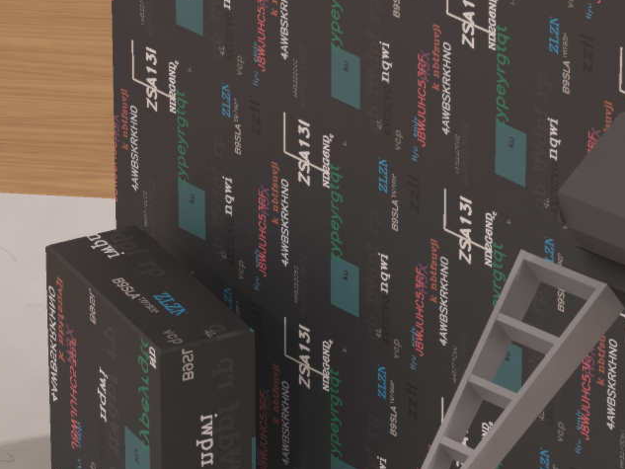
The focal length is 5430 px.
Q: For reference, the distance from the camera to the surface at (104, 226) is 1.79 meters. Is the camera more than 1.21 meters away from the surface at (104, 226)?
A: Yes.
